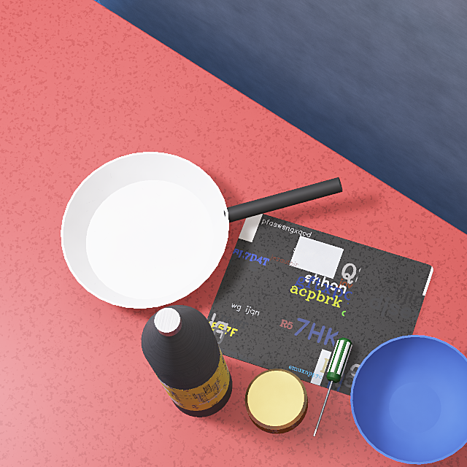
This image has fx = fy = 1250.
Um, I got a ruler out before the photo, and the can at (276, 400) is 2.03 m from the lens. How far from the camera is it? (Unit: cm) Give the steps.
Depth = 203.0 cm (from the question)
There's nothing to calculate: the depth is 203.0 cm.
